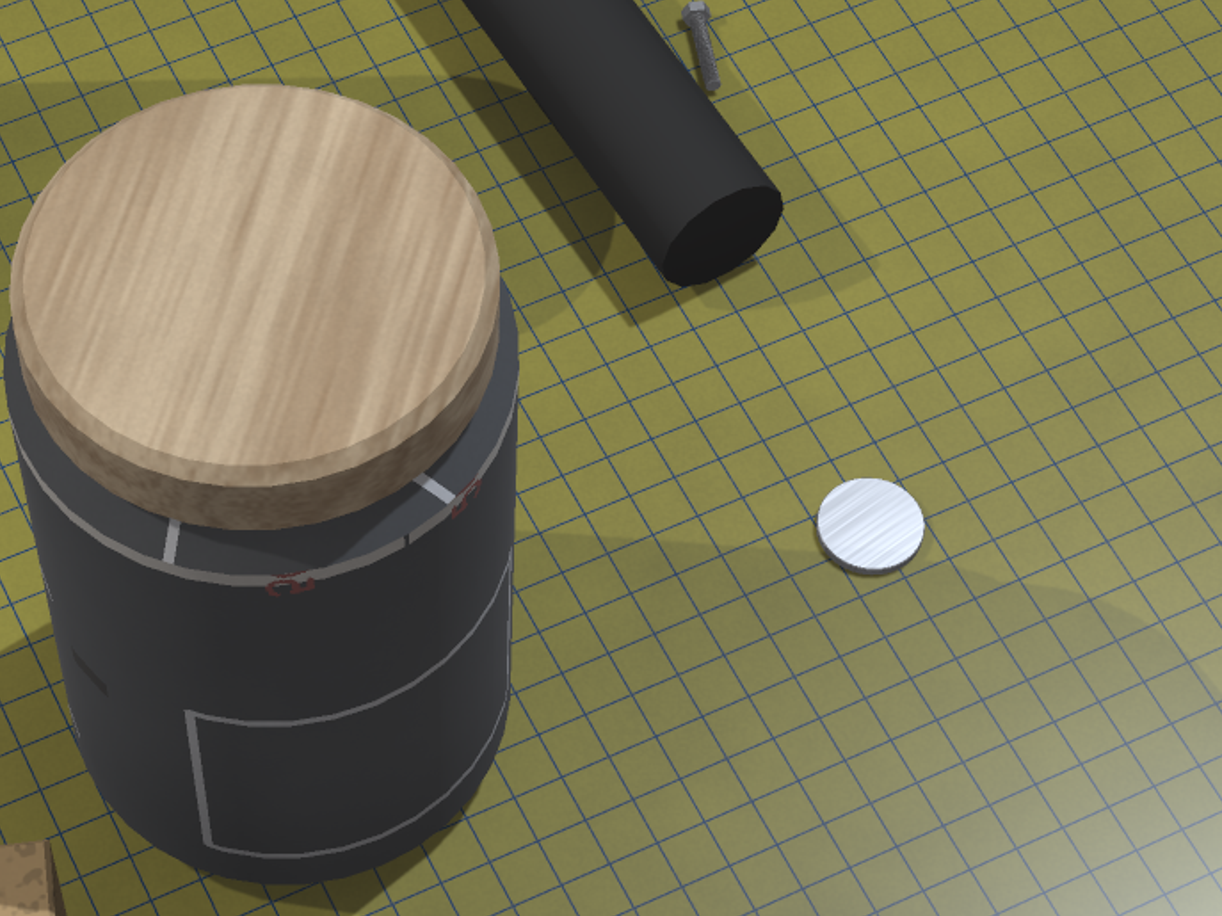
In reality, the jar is 2.7 inches wide.
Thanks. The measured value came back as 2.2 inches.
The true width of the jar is 2.2 inches.
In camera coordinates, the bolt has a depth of 20.3 inches.
